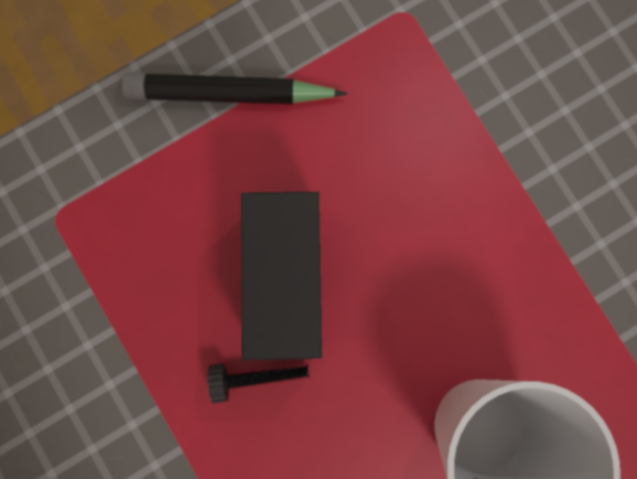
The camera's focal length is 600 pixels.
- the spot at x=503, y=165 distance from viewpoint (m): 0.41
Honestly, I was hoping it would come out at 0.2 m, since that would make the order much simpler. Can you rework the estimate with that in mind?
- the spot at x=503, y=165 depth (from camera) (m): 0.41
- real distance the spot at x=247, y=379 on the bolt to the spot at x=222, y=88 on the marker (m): 0.188
